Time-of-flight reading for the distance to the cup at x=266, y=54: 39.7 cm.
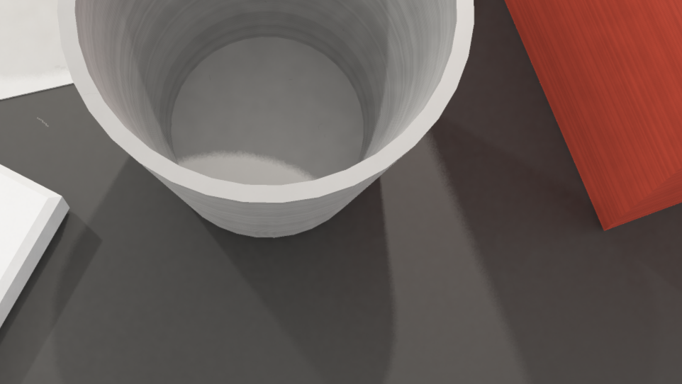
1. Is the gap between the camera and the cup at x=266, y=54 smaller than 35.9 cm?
no
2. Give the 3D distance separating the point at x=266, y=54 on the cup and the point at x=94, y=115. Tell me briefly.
Straight line: 12 cm.
